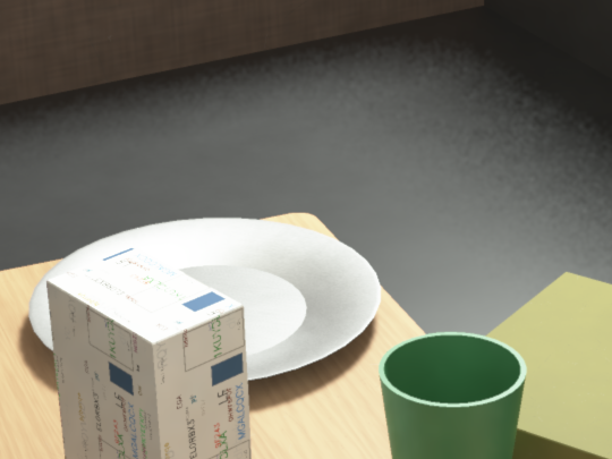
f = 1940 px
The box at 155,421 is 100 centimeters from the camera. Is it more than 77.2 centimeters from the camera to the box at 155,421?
yes
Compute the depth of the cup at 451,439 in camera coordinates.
104.6 centimeters
